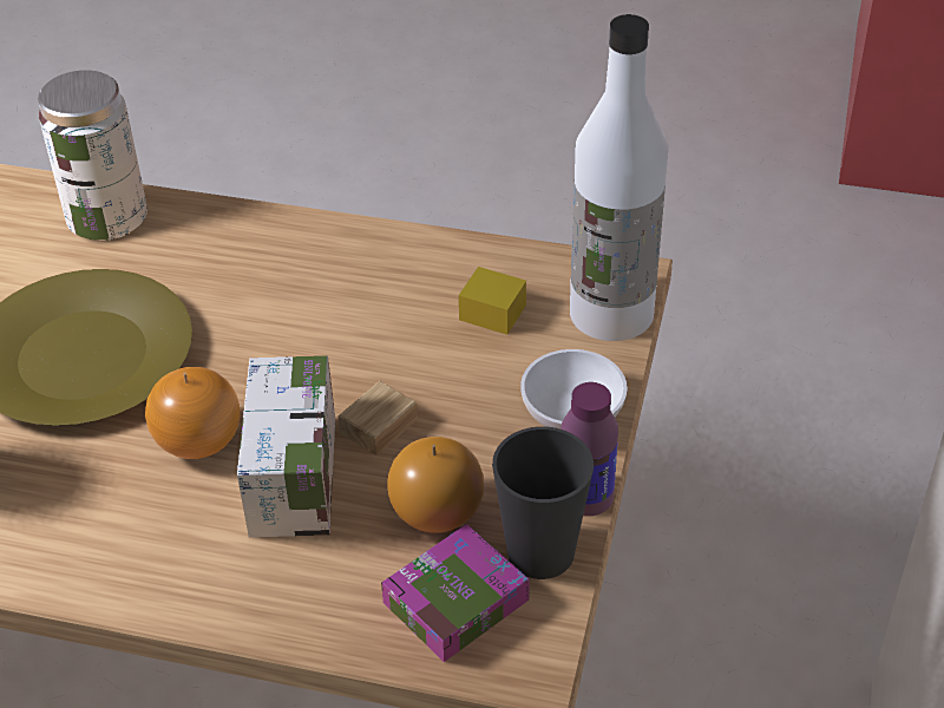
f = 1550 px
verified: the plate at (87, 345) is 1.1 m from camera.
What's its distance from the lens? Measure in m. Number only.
1.1

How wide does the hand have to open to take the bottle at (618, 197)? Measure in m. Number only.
0.059

